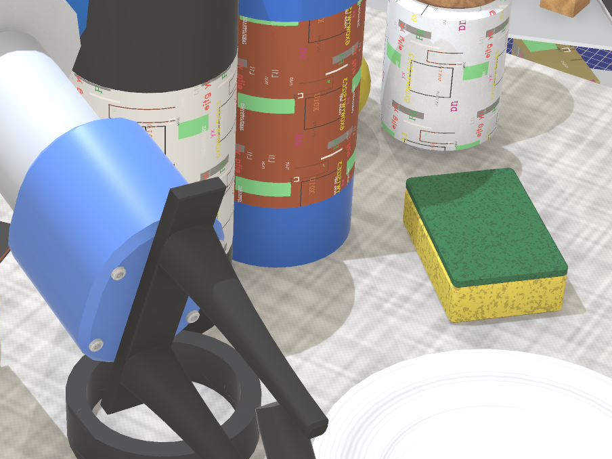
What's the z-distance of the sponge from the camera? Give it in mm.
1074 mm

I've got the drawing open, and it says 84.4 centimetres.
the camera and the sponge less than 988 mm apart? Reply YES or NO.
YES

